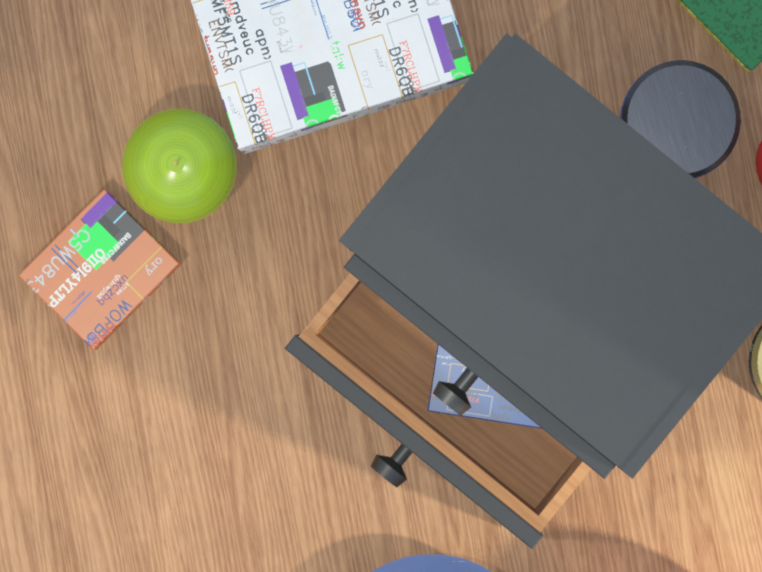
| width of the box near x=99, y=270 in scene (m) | 0.09 |
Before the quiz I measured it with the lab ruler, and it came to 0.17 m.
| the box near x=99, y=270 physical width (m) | 0.17 |
